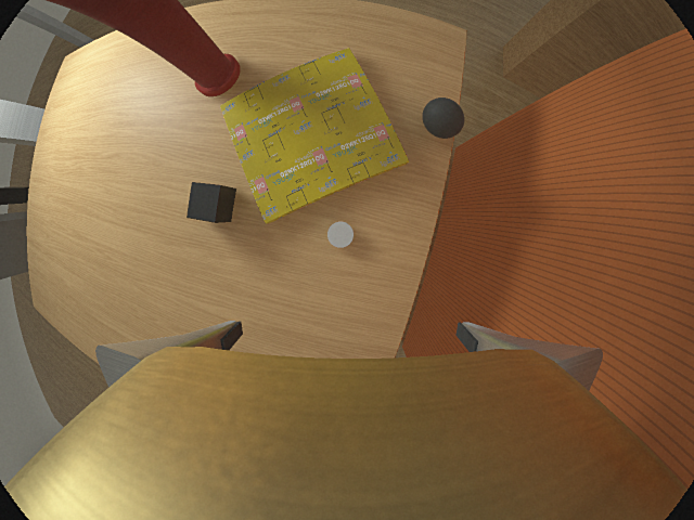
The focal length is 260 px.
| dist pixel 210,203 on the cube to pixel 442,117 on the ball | 14in. |
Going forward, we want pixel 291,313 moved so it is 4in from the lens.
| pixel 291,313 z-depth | 17in. |
